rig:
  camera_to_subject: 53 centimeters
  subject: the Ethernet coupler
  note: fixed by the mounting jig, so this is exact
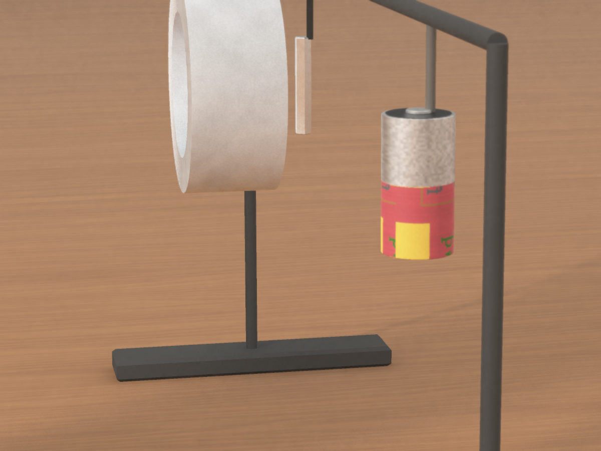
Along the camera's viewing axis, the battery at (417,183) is 63.8 centimeters out.
